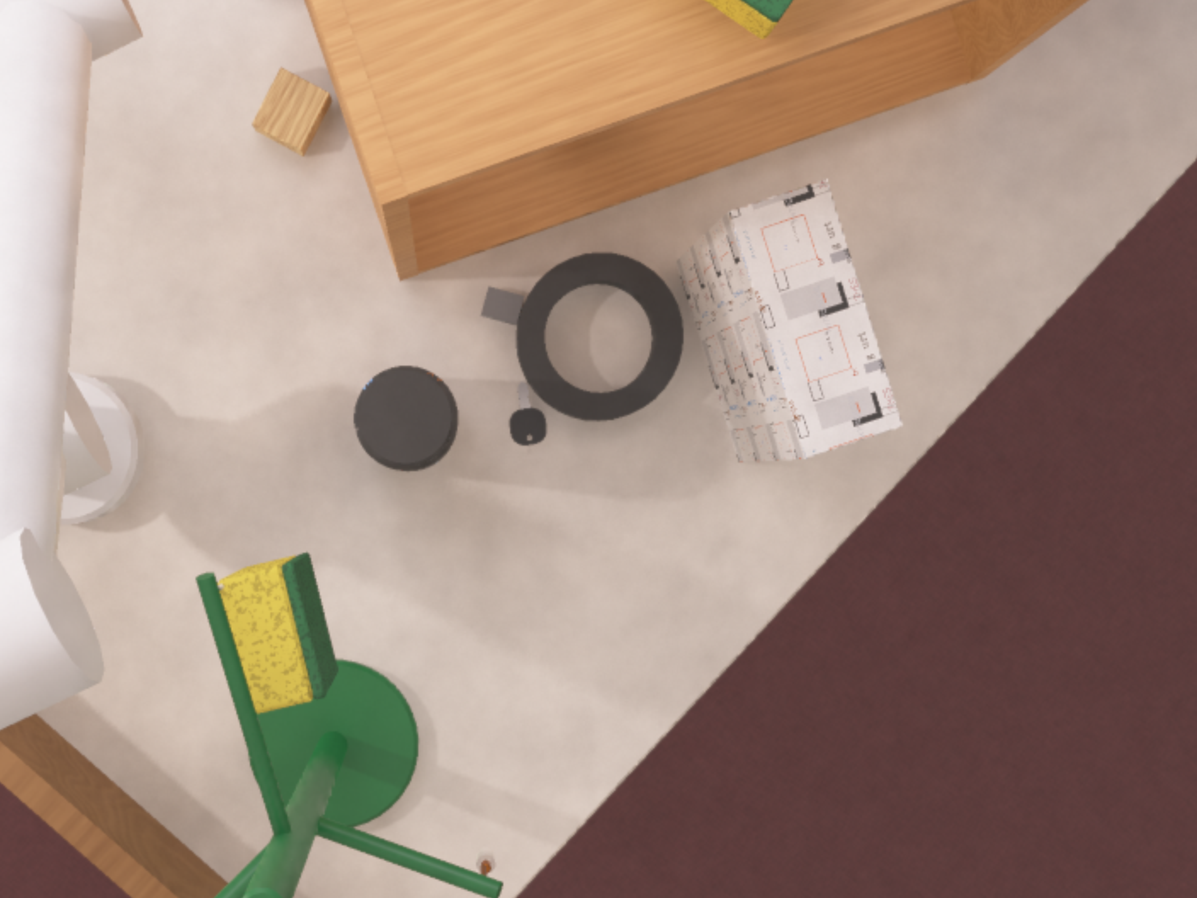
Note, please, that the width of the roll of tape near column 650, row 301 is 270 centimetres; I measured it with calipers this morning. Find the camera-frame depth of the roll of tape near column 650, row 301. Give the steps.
270 centimetres can't be right, so I'll go by the picture.
Real size ≈ 11.2 cm
Edge pixels: (526, 300), (672, 373)
Size in pixels = √((672 - 526)² + (373 - 300)²) = 163 px
Focal length ≈ 1680 px
Distance = focal length · real size / size in pixels = 1680 · 11.2 / 163 = 115.4 cm
